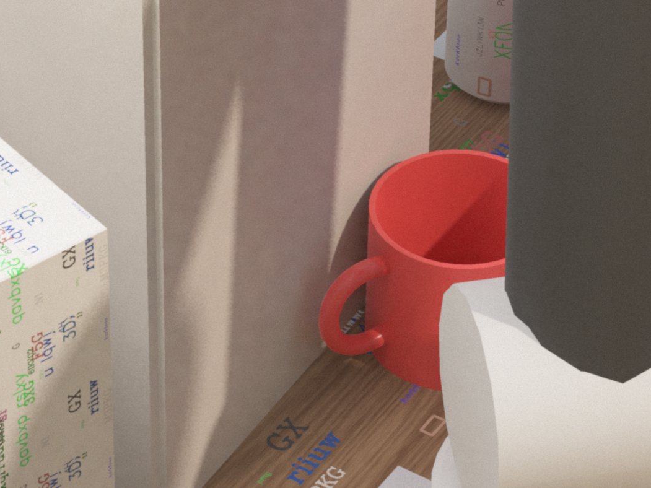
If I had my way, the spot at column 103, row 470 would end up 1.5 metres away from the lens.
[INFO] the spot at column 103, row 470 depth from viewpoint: 1.47 metres
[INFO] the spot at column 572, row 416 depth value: 1.54 metres
